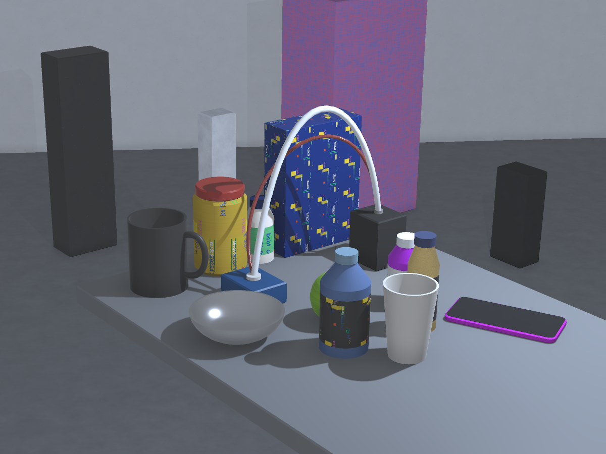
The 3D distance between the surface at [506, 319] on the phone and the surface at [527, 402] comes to 22 centimetres.
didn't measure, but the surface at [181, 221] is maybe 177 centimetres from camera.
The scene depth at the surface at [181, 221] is 170 centimetres.
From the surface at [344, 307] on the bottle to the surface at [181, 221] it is 34 centimetres.
